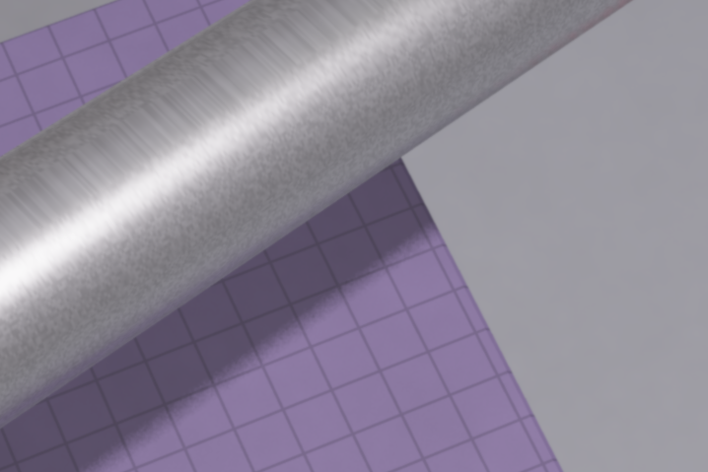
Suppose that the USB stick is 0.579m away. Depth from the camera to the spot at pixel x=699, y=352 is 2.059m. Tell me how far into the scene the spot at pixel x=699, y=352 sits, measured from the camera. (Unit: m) 2.059
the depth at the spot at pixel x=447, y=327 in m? 1.125
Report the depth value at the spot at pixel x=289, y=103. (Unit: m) 0.711
